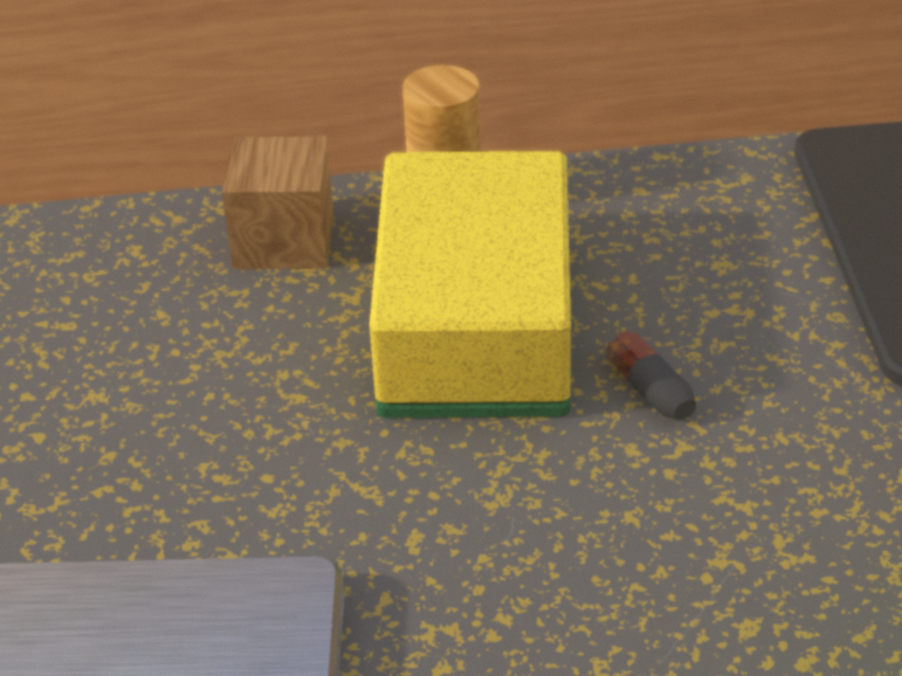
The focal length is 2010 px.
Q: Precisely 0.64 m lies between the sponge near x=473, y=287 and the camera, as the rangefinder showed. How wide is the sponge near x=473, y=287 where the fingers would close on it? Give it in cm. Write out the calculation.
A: Depth = 64.0 cm (from the question)
Edge pixels: (373, 285), (568, 283)
Apparent size = sqrt((568 - 373)^2 + (285 - 283)^2) = 195 px
Real size = depth * apparent size / focal length = 64.0 * 195 / 2010 = 6.2 cm
